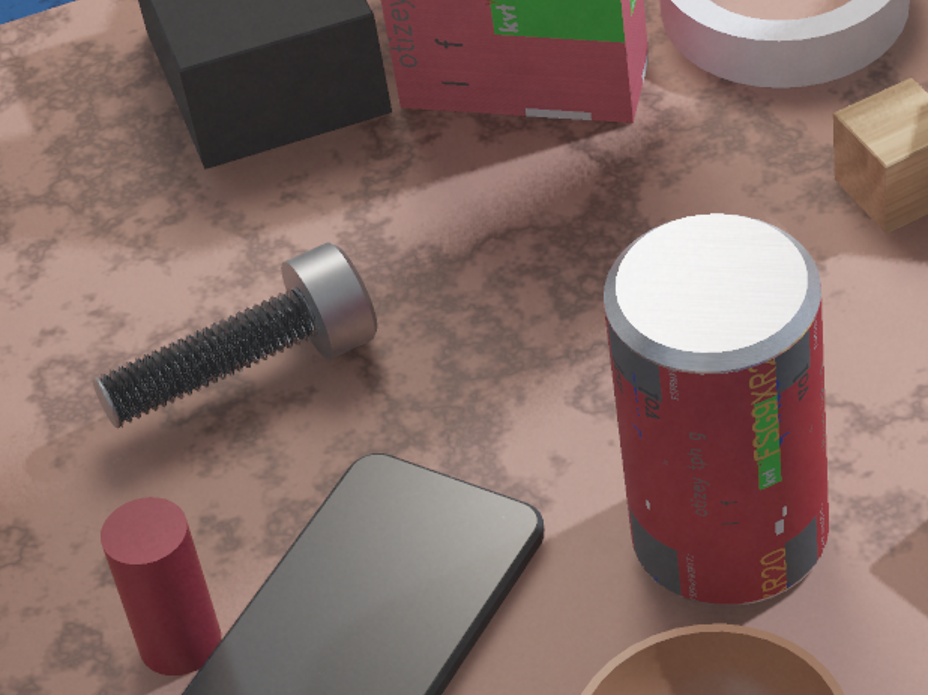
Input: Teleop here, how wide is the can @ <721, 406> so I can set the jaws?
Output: 0.064 m.
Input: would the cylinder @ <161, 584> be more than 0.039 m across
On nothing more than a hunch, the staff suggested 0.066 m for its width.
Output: No.
